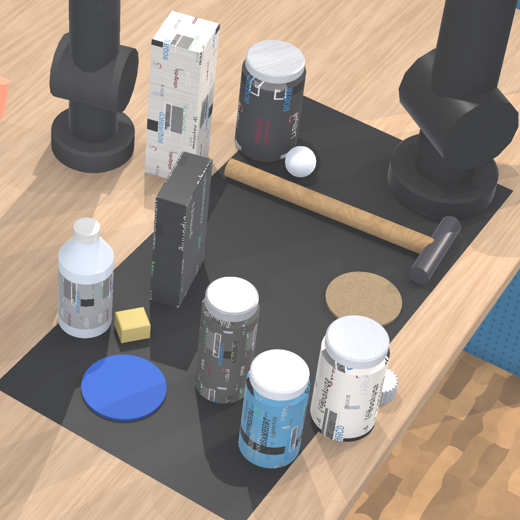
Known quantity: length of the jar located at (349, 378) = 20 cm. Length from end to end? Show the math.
Physical size ≈ 20.0 cm (from the question)
So the length is 20.0 cm.
